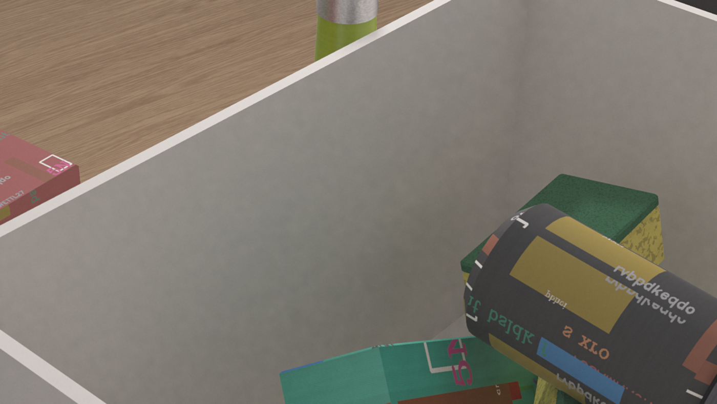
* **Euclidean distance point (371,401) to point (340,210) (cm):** 17
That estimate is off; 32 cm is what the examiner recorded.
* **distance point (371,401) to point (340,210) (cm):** 32
